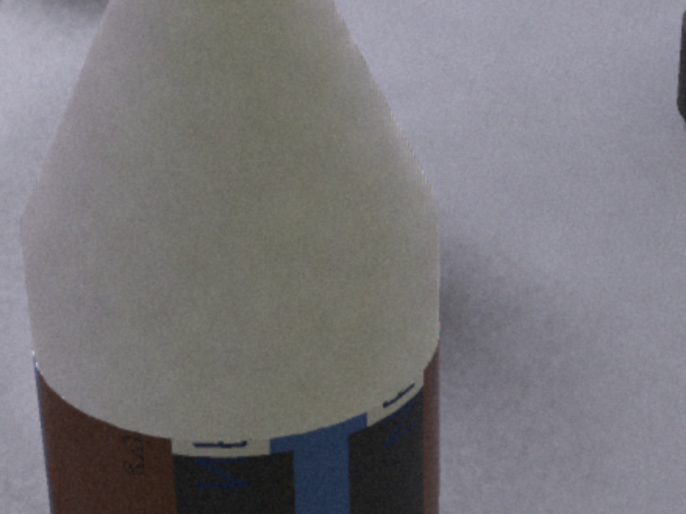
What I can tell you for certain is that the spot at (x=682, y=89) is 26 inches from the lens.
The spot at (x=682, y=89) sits 26 inches from the camera.
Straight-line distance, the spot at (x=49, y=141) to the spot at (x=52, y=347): 14 inches.
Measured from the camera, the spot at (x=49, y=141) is 26 inches away.
